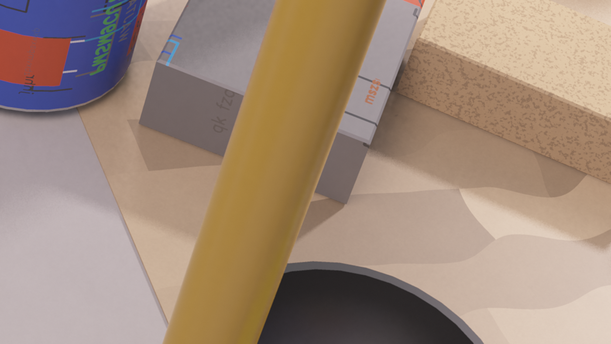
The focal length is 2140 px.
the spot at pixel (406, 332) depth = 24.2 in
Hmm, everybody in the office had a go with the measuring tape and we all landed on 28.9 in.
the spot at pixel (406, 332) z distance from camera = 28.9 in
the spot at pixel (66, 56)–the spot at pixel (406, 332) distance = 6.3 in
